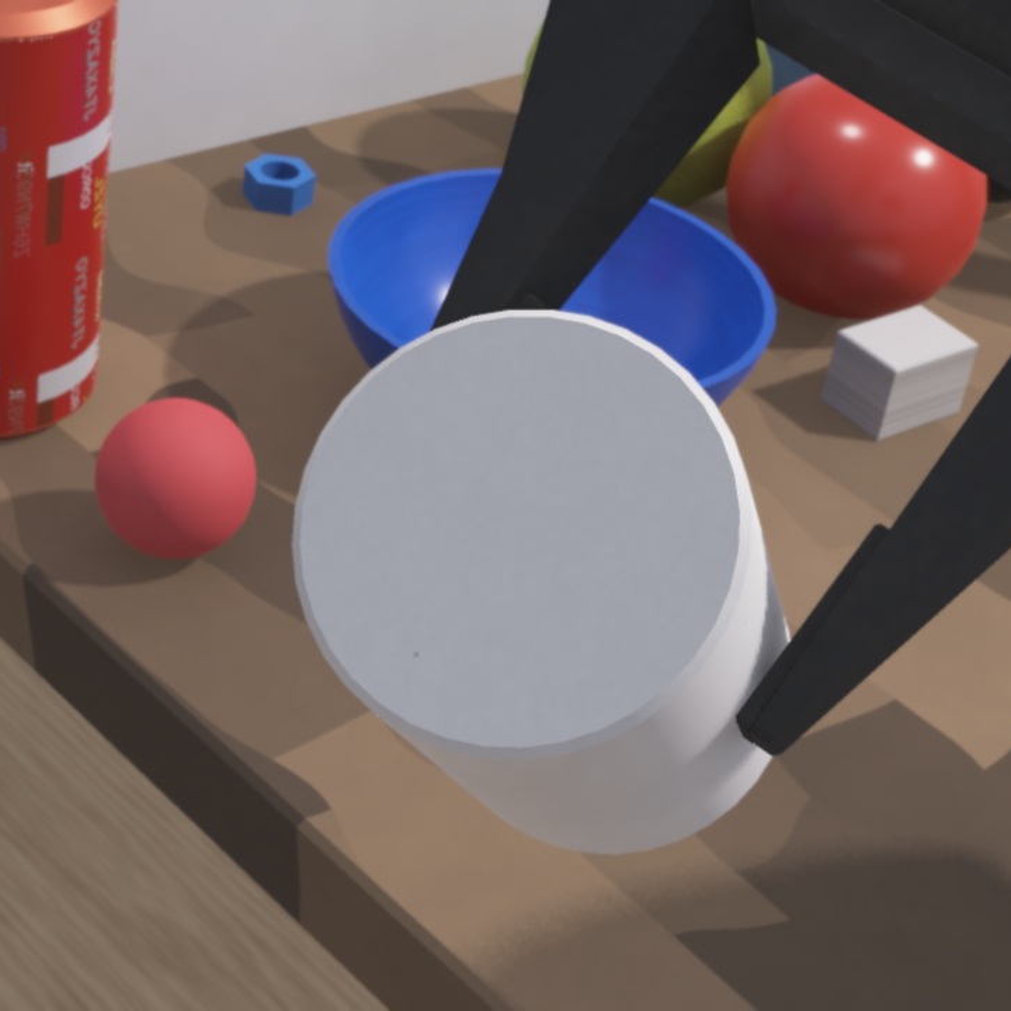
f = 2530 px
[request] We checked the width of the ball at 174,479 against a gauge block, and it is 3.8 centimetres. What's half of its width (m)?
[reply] 0.019 metres
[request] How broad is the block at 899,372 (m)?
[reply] 0.032 metres
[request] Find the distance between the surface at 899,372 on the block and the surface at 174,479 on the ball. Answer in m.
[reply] 0.216 metres
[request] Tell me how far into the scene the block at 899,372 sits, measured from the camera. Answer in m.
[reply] 0.695 metres
